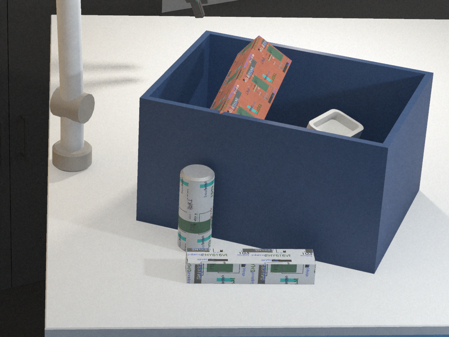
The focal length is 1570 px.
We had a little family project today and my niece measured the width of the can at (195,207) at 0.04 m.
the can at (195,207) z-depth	1.84 m.
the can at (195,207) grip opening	0.04 m.
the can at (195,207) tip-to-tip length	0.1 m.
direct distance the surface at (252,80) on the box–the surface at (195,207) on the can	0.17 m.
